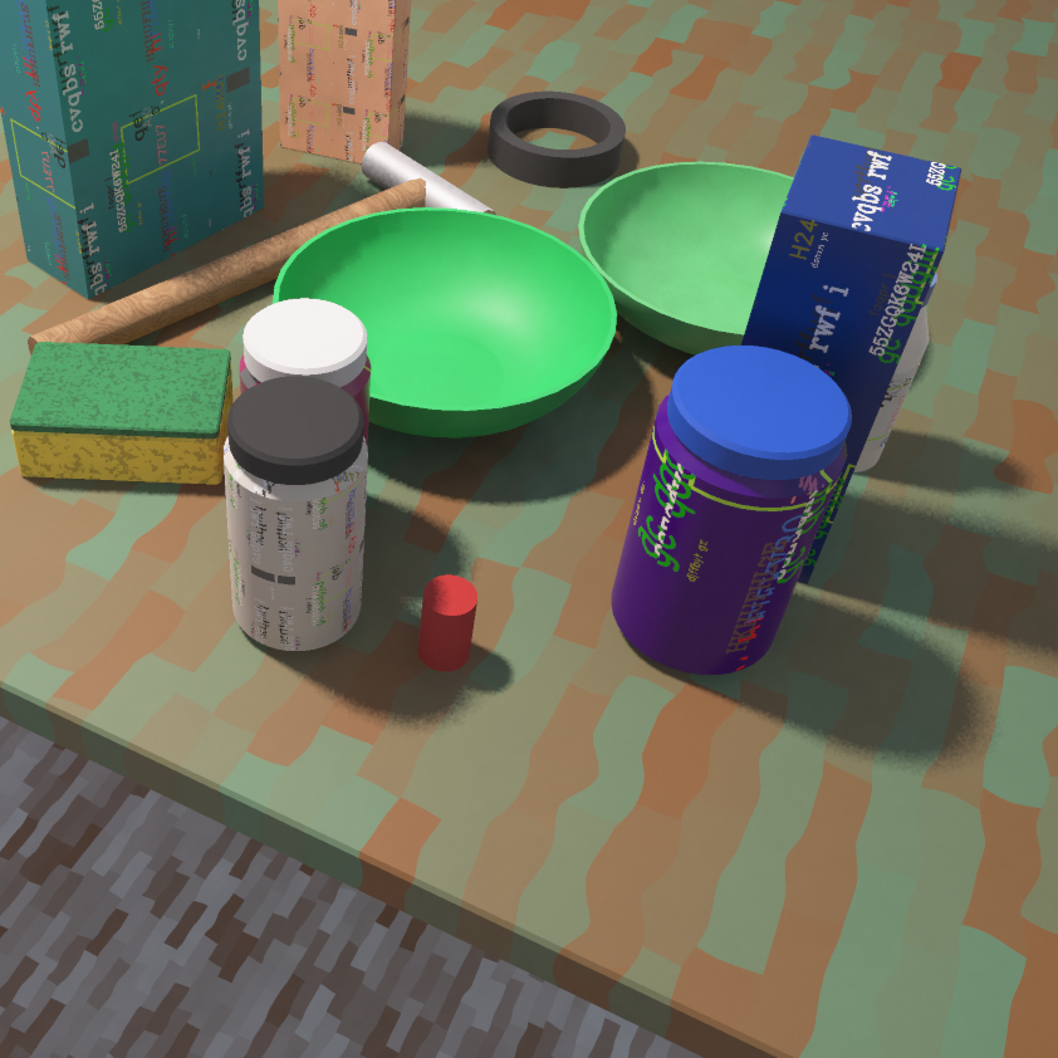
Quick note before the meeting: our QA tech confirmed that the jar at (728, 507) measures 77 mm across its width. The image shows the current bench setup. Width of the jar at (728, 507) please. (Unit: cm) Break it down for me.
True size = 7.7 cm (your figure)
So the width is 7.7 cm.
